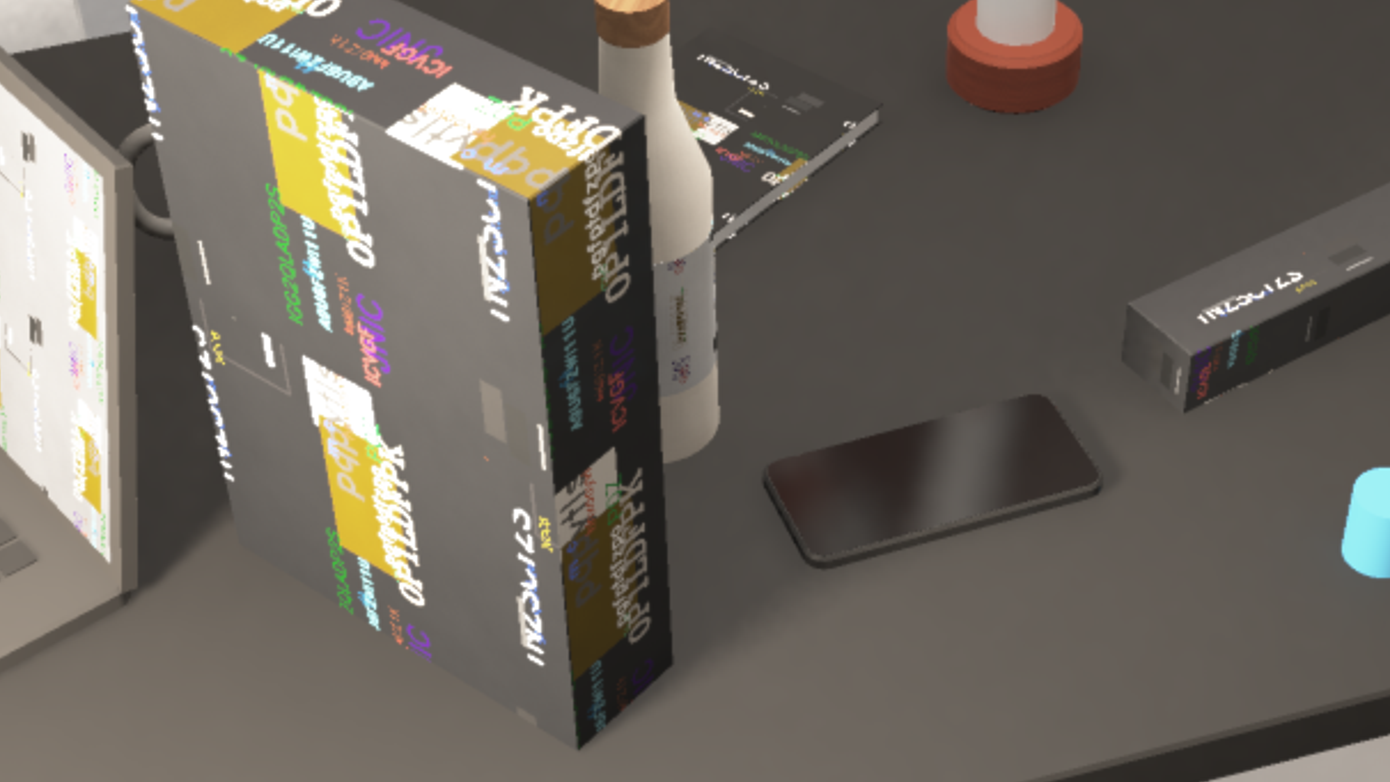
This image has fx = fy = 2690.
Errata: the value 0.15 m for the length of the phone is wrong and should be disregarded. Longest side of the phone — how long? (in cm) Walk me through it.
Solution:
Distance from the camera ≈ 119.9 cm
Opposite edges: (782, 520), (1079, 440)
Apparent size = sqrt((1079 - 782)^2 + (520 - 440)^2) = 308 px
Physical size = distance from the camera * apparent size / focal length = 119.9 * 308 / 2690 = 13.7 cm
